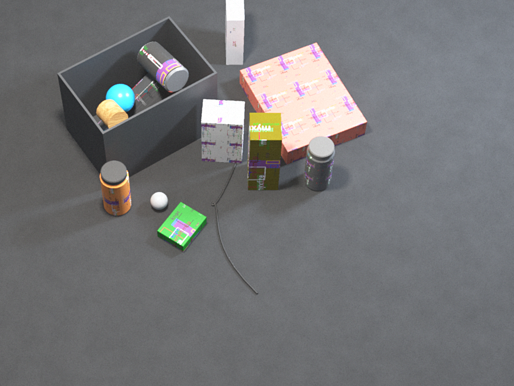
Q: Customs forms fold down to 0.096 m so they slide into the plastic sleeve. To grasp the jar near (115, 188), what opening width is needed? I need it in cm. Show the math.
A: Depth ≈ 273.9 cm
Endpoints: (101, 190), (129, 186)
Size in pixels = √((129 - 101)² + (190 - 186)²) = 28 px
Focal length ≈ 1230 px
Real size = depth × size in pixels / focal length = 273.9 × 28 / 1230 = 6.2 cm
